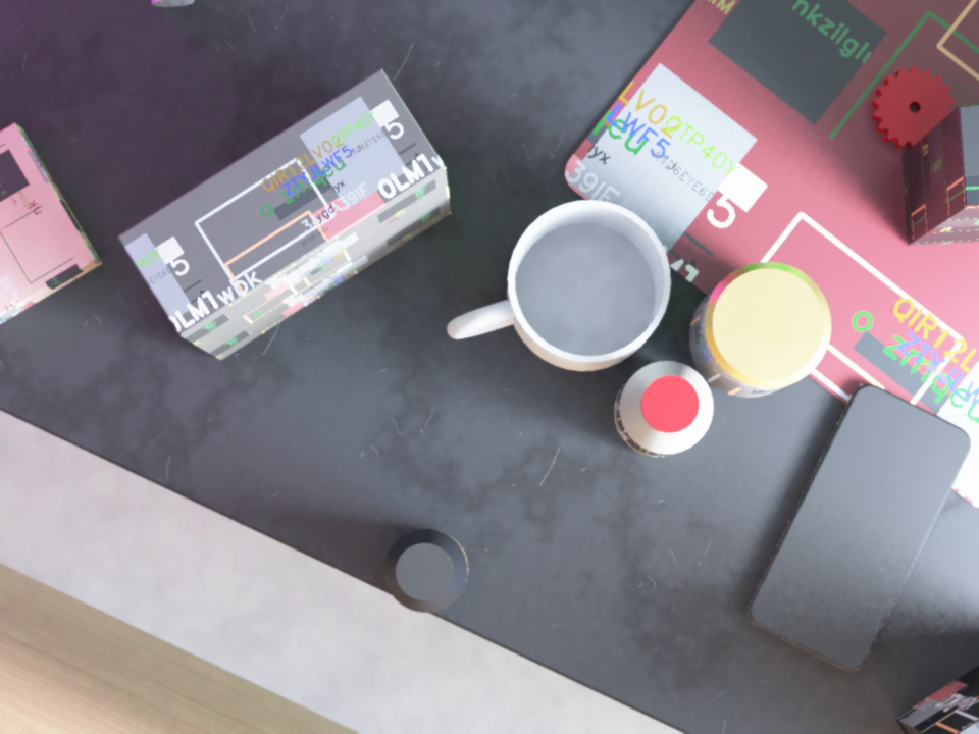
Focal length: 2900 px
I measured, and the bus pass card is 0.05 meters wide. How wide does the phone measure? The width across the phone works out to 0.07 meters.
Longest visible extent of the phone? The overall length of the phone works out to 0.15 meters.
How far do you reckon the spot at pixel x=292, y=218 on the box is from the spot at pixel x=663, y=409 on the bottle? As the crow flies, the spot at pixel x=292, y=218 on the box to the spot at pixel x=663, y=409 on the bottle is 0.23 meters.
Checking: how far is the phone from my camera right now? The phone is at a depth of 1.61 meters.
